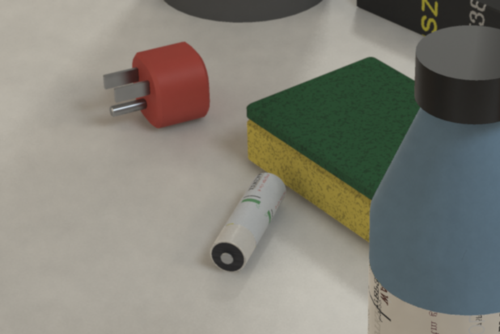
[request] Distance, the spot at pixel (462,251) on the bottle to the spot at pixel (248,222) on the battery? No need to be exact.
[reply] 21 centimeters
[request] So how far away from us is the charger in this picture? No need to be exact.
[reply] 72 centimeters
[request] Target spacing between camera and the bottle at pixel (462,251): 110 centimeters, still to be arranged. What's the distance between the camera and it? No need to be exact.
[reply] 46 centimeters
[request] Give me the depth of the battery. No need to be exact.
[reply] 65 centimeters
